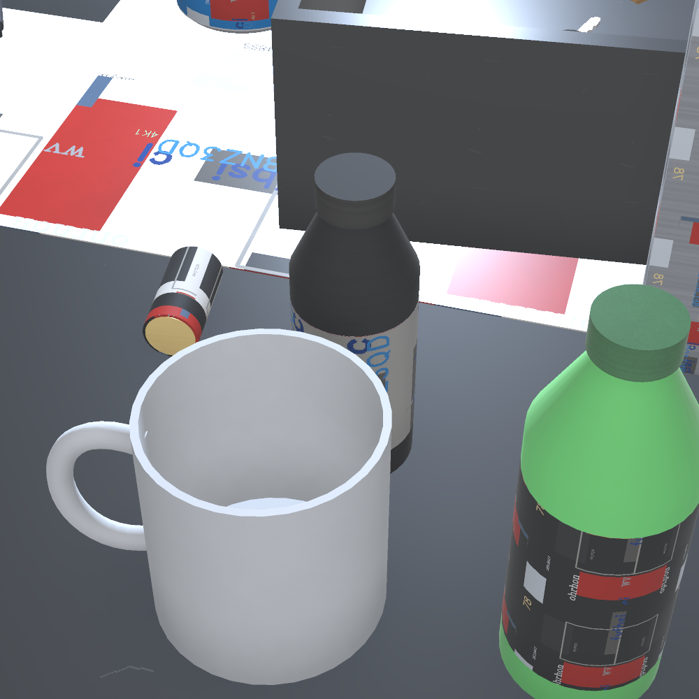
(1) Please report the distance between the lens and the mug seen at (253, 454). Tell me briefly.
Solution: About 57.5 cm.
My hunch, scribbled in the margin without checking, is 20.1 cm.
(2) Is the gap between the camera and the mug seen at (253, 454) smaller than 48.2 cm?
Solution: No.
